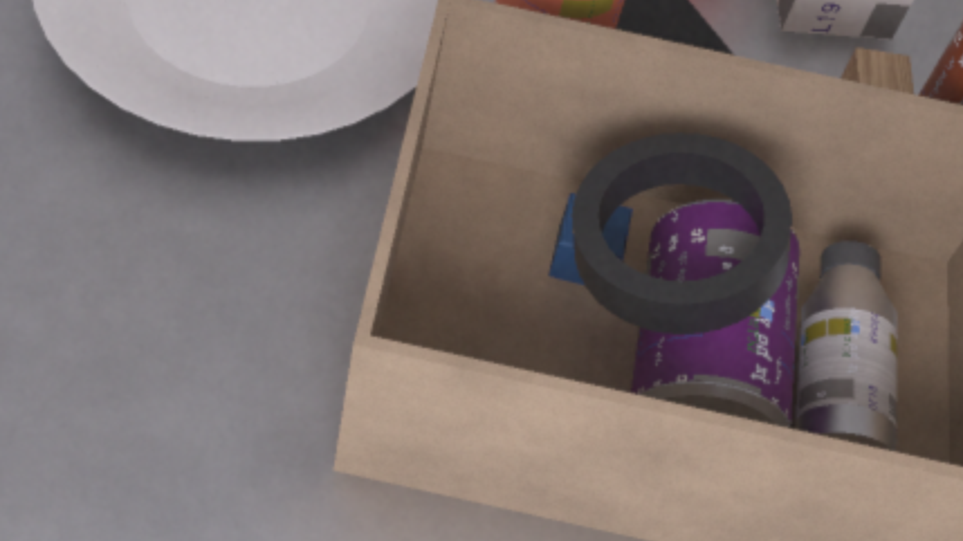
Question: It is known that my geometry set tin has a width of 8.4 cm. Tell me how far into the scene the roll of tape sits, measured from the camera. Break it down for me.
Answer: True size ≈ 9.8 cm
Opposite edges: (573, 233), (789, 233)
Size in the image = 789 - 573 = 216 px
Focal length ≈ 1590 px
Distance from the camera = focal length · true size / size in the image = 1590 · 9.8 / 216 = 72.1 cm
